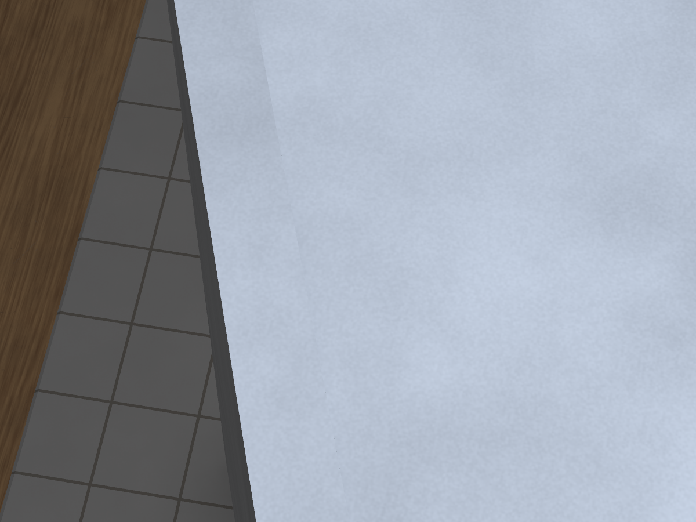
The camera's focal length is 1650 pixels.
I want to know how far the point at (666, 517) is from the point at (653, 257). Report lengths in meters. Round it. 0.05 m or so.
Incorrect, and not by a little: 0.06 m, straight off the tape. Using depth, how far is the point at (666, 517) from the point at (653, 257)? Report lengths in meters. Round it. That's given as 0.06 m.
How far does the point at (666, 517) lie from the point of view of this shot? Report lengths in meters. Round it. That's 0.33 m.
